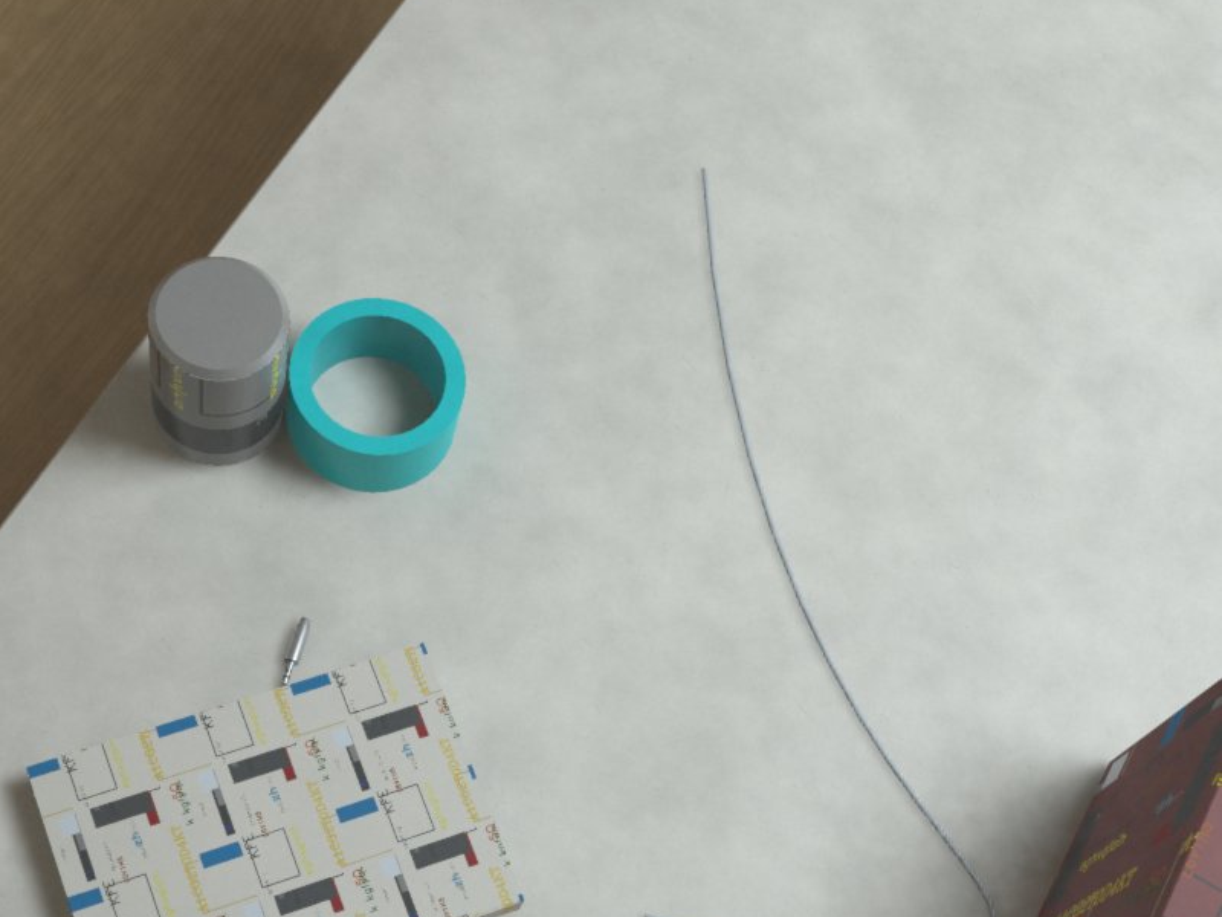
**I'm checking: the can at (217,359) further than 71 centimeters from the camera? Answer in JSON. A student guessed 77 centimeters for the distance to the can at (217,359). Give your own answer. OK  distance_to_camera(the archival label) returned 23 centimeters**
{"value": true}

